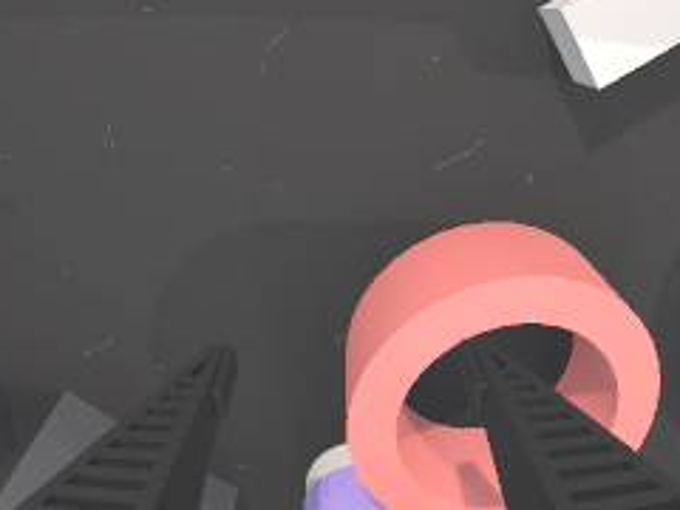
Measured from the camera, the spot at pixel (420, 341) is 18.8 centimeters away.
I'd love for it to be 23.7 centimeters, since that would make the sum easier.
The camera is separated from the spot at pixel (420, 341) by 18.8 centimeters.
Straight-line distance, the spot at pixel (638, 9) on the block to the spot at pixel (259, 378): 19.2 centimeters.
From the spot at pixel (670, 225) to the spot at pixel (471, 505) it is 12.9 centimeters.
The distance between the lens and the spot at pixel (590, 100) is 20.9 centimeters.
